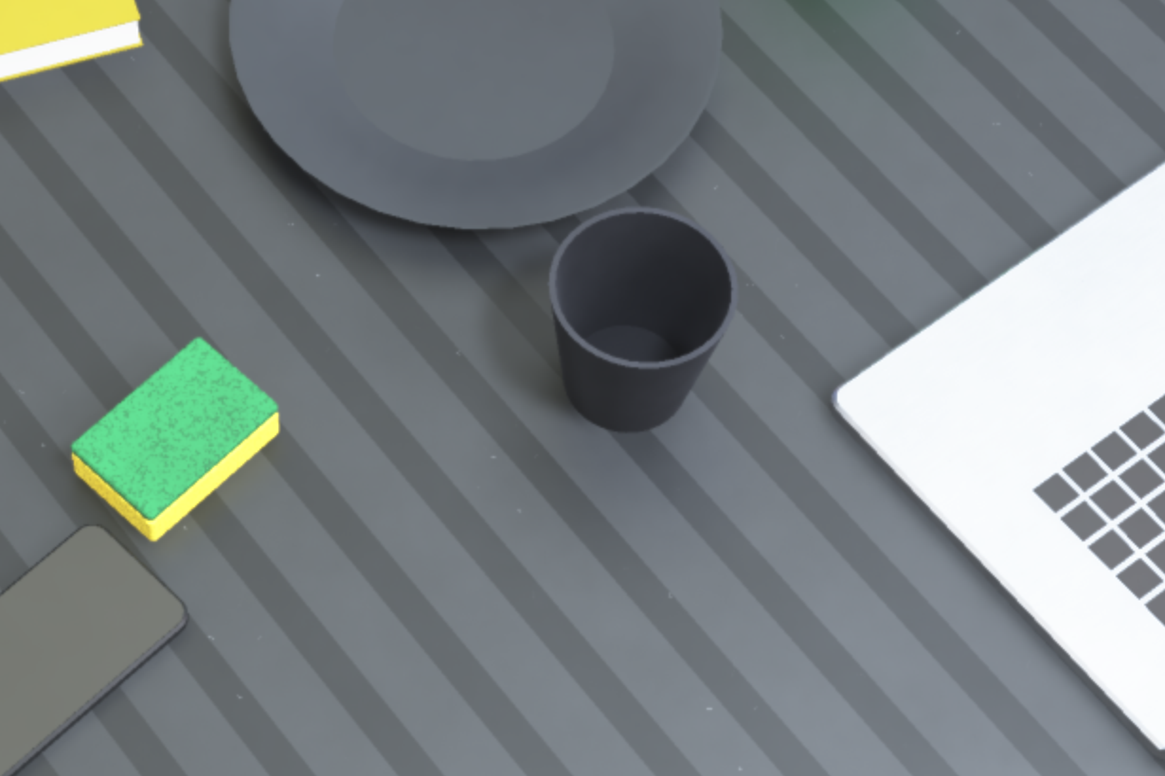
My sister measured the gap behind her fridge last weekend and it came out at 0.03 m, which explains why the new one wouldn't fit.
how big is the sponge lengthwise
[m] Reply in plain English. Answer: That's around 0.09 m.
